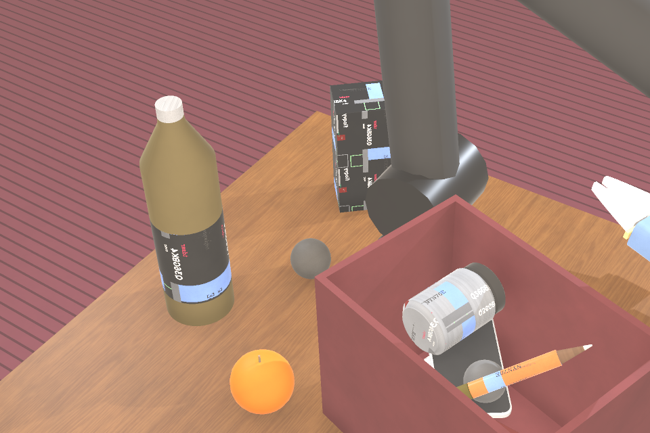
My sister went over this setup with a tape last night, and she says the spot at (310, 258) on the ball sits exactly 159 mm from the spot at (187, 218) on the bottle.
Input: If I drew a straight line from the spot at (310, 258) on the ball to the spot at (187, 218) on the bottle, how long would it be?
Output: 159 mm.
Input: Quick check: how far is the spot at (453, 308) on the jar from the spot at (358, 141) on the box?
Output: 312 mm.
